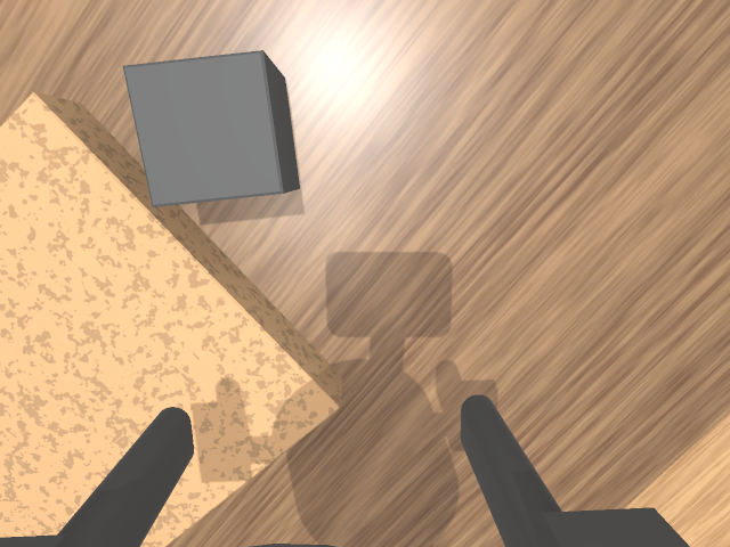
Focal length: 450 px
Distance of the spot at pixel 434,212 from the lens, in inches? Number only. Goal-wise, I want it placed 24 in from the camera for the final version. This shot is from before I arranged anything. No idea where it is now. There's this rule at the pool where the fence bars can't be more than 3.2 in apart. 7.9
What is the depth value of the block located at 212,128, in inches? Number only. 5.8
